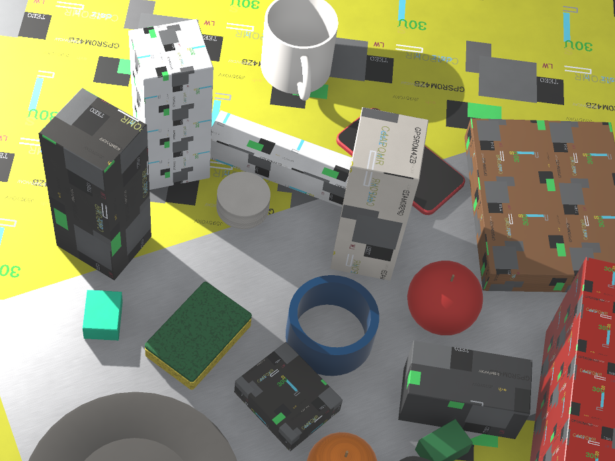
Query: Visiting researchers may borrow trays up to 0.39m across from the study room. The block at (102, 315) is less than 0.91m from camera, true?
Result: no
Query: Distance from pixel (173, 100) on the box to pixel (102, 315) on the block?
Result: 0.23m
